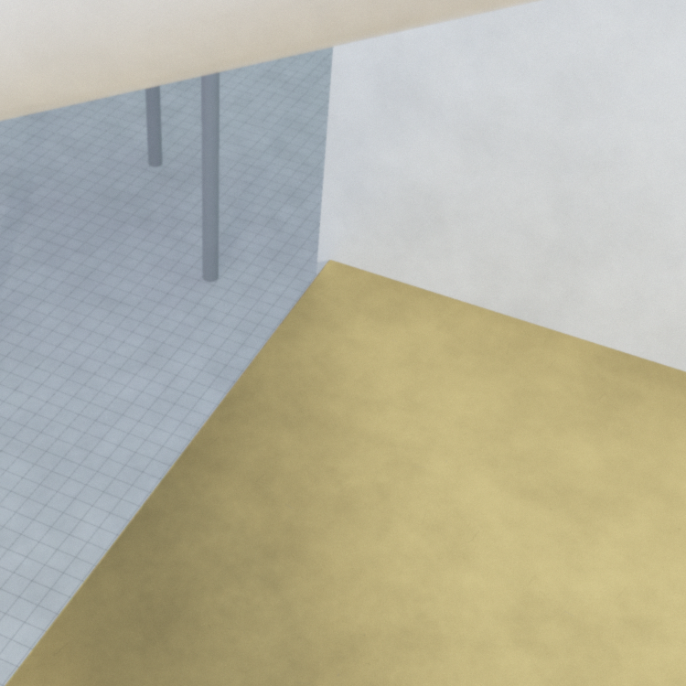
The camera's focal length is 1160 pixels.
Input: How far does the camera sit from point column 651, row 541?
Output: Depth: 30.6 in.
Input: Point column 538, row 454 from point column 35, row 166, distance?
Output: My estimate is 64 in.
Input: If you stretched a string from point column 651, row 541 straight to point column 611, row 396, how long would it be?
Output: Roughly 5.5 in in a straight line.
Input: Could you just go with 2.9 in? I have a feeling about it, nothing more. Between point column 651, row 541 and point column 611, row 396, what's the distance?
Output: About 5.5 in apart.
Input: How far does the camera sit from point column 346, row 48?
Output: The camera is 34 in from point column 346, row 48.
